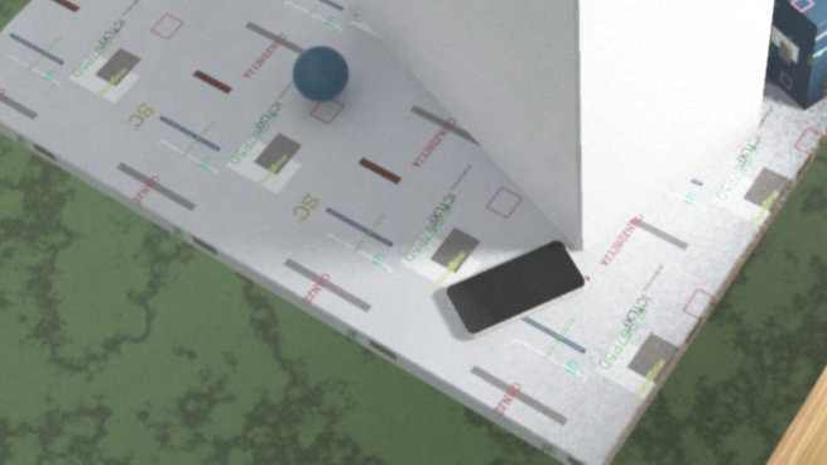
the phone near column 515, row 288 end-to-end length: 0.14 meters.
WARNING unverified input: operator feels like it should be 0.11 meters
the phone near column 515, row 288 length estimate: 0.14 meters.
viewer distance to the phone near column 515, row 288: 1.94 meters.
